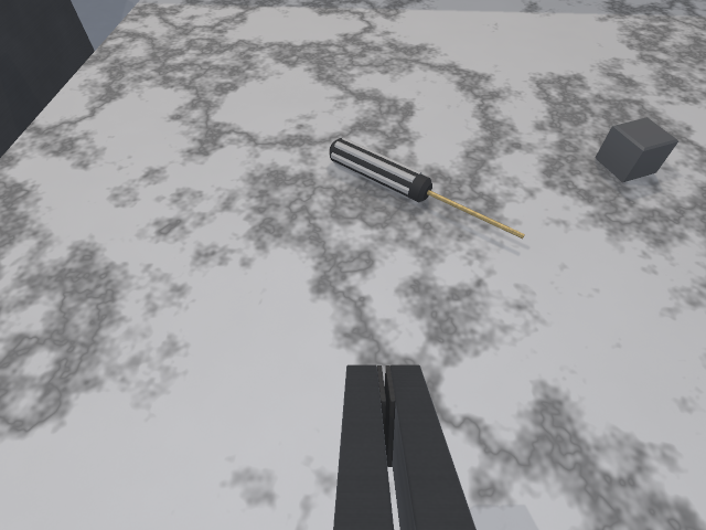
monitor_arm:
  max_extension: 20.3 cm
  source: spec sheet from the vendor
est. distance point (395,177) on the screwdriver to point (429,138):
7.3 cm
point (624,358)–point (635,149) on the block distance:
15 cm
